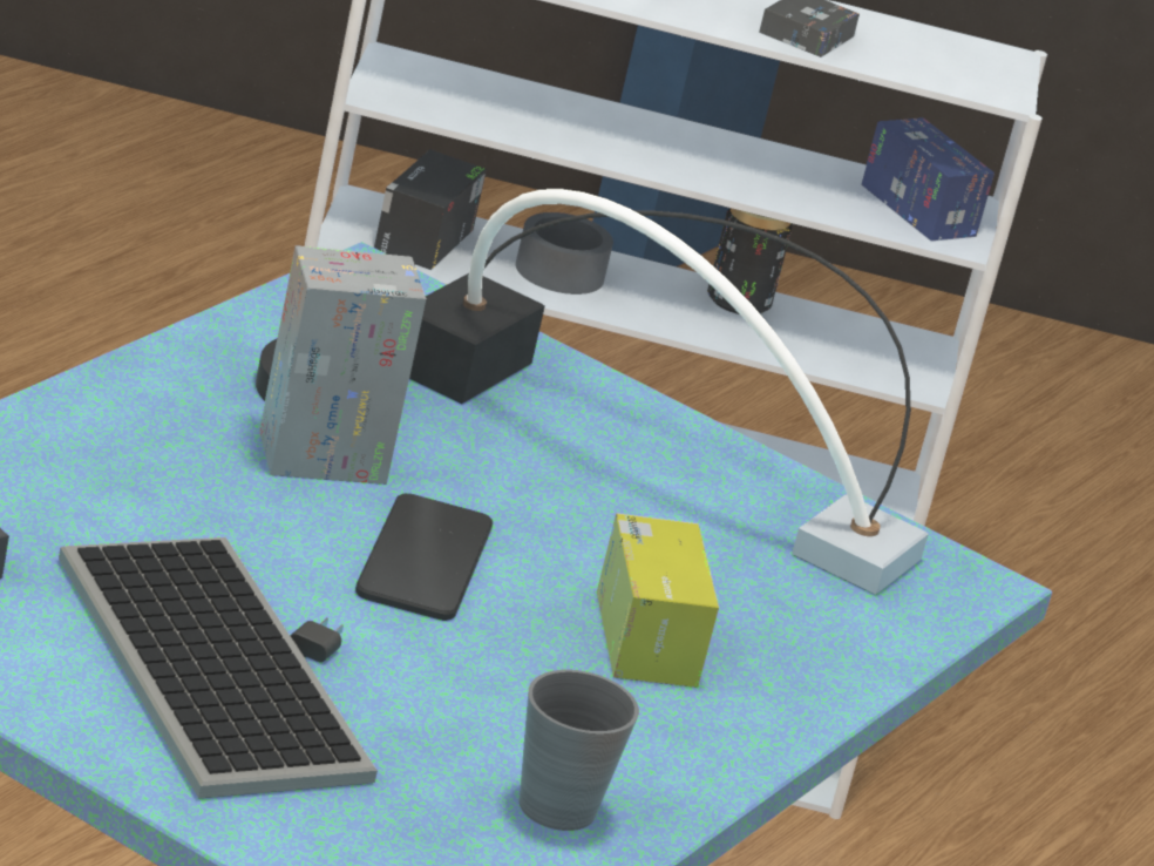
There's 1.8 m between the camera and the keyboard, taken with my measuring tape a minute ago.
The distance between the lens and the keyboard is 1.8 m.
